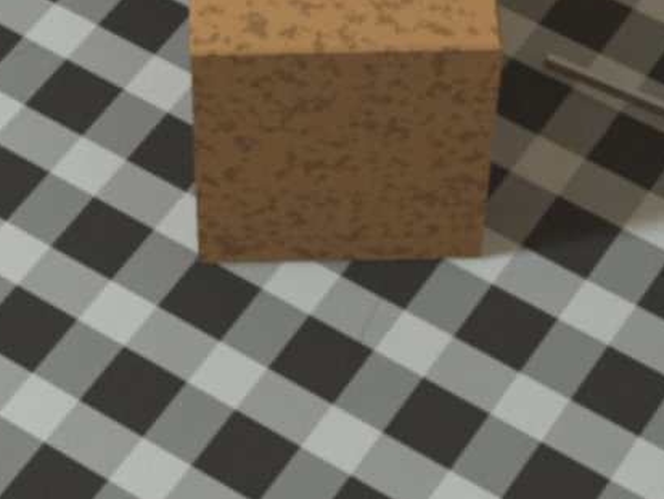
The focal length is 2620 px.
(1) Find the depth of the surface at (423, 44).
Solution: 53.2 cm.
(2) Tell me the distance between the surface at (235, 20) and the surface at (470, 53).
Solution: 4.8 cm.
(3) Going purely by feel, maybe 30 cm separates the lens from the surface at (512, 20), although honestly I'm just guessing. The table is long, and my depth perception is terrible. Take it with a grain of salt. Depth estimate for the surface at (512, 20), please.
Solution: 63.4 cm.
